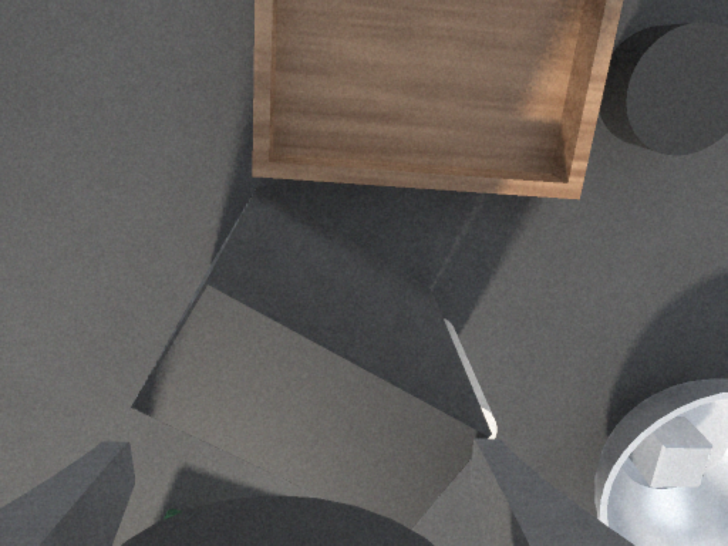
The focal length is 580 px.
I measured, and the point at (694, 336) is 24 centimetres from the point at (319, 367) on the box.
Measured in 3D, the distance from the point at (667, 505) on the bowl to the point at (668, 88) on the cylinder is 24.3 centimetres.
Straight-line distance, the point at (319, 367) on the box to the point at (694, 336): 24 centimetres.
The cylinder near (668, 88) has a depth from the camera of 23.7 centimetres.
